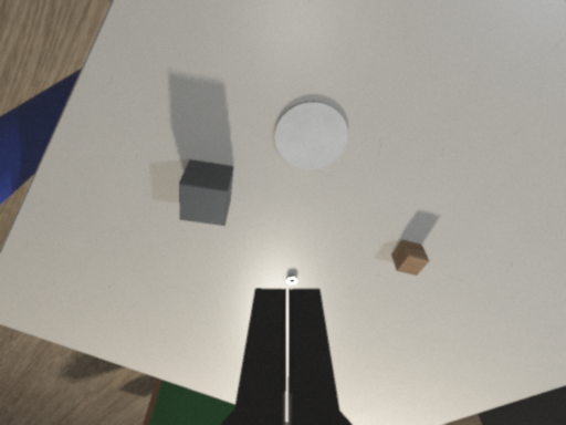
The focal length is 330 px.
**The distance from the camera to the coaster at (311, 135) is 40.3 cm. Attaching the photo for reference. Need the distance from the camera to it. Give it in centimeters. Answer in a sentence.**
It's 40.3 centimeters away.

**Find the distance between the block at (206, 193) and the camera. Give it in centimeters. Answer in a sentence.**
That's 39.3 centimeters.

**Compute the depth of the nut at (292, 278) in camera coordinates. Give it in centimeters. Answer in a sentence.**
The camera is 56.3 centimeters from the nut at (292, 278).

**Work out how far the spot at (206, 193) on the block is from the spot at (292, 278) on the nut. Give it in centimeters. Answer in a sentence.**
I get 24.2 centimeters.

